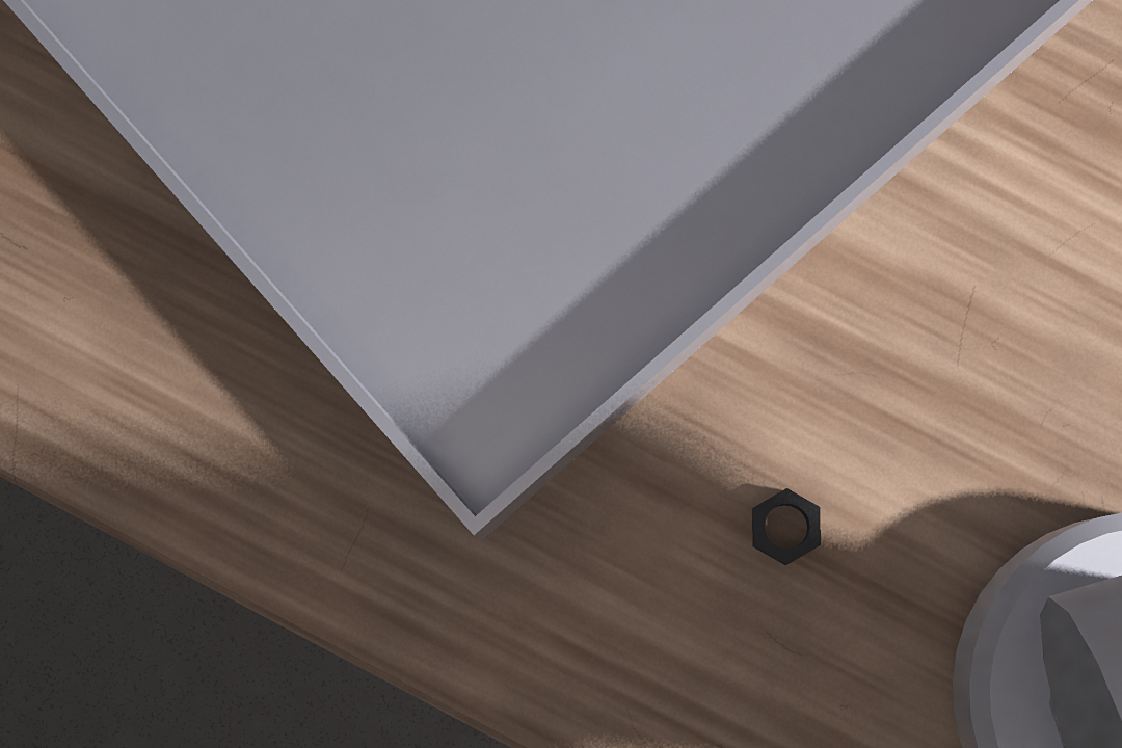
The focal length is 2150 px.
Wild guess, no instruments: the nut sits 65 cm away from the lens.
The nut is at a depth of 52 cm.
